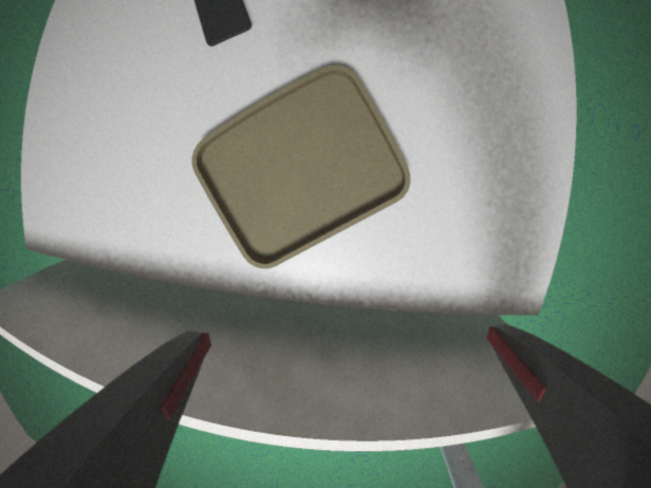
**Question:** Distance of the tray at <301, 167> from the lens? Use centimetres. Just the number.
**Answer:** 35.5

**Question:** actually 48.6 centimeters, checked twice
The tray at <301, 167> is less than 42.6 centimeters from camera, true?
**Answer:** no

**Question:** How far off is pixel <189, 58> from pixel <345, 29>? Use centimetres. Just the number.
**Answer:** 31

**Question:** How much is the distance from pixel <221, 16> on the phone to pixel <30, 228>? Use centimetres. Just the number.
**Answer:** 80.9

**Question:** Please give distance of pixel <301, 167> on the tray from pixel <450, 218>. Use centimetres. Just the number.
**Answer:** 30.2

